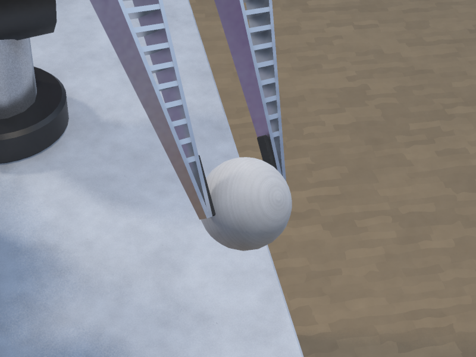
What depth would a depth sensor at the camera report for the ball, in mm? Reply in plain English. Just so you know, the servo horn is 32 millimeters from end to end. The range from the camera to the ball is 418 millimeters.
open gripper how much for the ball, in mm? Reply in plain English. The ball measures 36 millimeters across.
